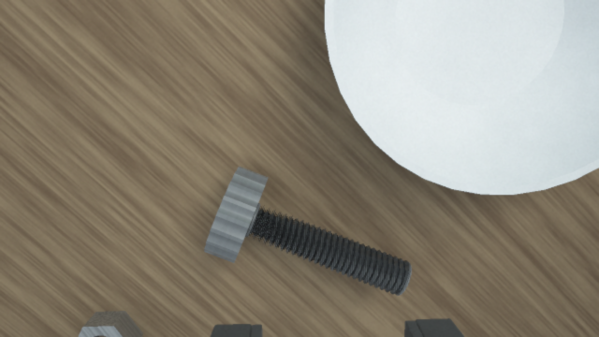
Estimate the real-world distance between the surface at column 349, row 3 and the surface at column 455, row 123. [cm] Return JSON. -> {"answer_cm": 6.7}
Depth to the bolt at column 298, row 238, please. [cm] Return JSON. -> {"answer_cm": 18.4}
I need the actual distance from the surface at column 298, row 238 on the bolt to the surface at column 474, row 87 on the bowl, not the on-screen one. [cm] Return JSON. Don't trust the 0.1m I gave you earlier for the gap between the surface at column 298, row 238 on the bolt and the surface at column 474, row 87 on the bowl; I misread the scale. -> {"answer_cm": 9.8}
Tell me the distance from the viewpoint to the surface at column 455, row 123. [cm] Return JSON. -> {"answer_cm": 18.8}
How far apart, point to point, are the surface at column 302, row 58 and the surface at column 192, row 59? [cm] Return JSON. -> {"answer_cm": 4.8}
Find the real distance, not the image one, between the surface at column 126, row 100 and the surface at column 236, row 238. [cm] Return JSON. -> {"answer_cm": 8.2}
